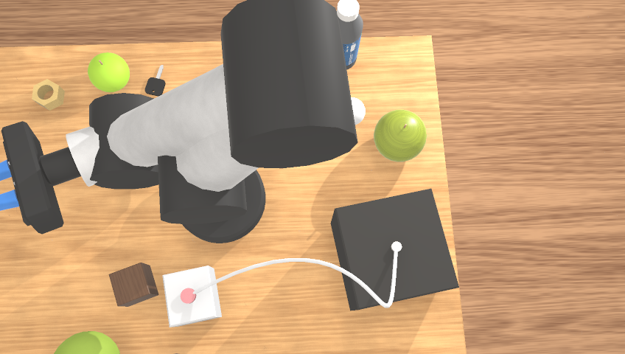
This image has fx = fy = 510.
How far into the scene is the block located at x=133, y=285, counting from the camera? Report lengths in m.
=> I'd estimate 0.681 m.
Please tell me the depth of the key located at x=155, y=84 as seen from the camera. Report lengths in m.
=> Roughly 0.803 m from the viewpoint.
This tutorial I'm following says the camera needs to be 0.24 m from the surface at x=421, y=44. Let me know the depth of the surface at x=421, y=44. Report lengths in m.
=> Somewhere near 0.831 m.
